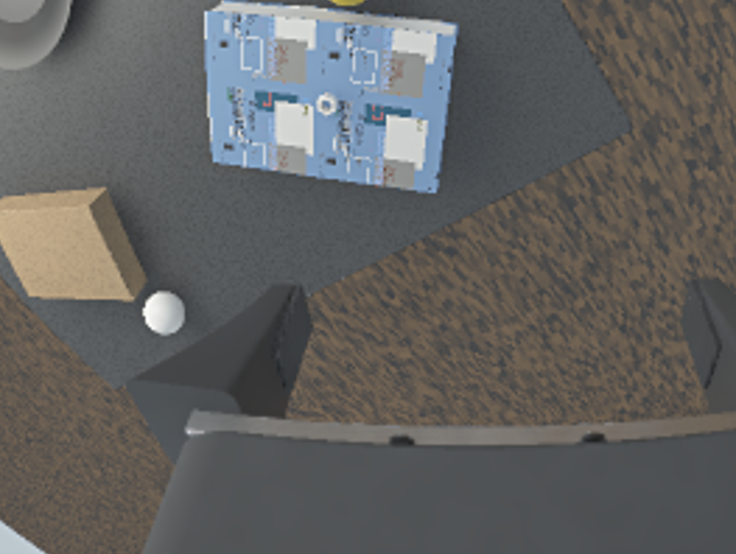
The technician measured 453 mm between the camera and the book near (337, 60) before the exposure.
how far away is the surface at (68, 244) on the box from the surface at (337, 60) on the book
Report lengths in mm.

401 mm.

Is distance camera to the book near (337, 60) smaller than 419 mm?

No.

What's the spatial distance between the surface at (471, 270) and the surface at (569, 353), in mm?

441 mm.

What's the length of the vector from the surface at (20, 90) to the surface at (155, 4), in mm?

217 mm.

